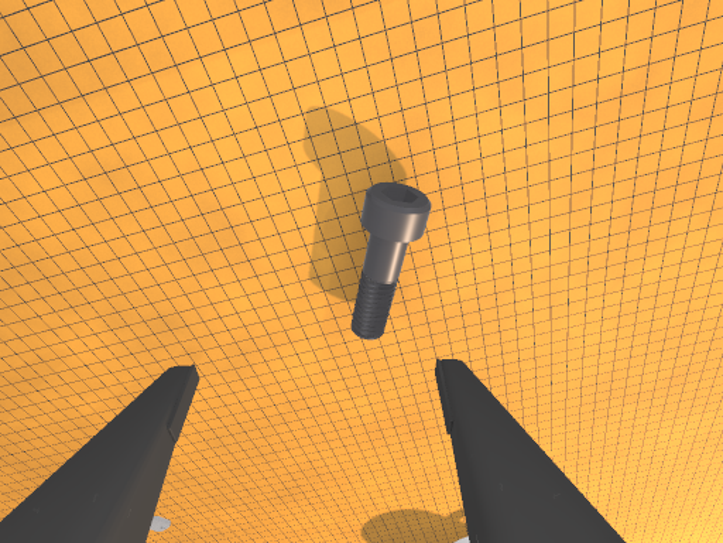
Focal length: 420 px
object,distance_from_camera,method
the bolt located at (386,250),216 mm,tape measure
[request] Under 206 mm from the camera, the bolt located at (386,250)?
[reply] no
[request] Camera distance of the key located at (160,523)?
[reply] 408 mm
